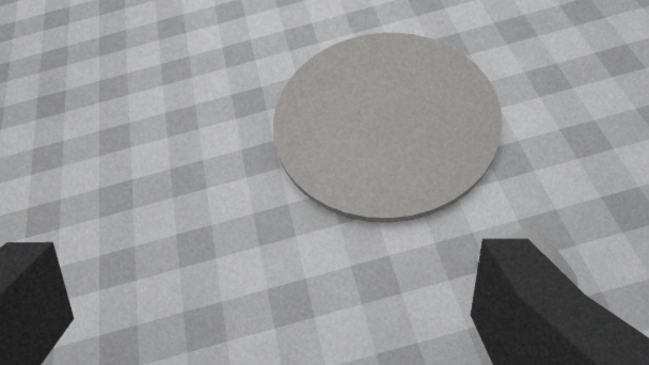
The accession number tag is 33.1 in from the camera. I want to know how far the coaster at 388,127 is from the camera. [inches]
7
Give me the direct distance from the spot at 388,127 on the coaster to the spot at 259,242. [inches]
2.5
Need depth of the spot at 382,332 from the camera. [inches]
5.7
